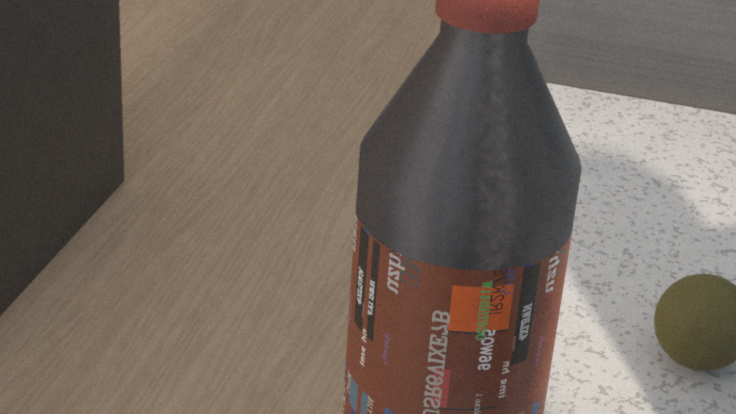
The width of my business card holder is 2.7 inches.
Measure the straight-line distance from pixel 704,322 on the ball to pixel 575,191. 6.3 inches
